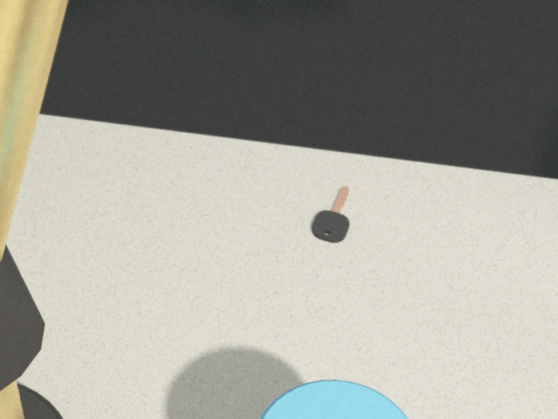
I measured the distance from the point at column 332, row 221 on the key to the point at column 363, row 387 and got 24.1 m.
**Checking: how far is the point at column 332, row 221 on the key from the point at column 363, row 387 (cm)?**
About 24.1 centimetres, going by the photo. Is 24.1 m a typo?

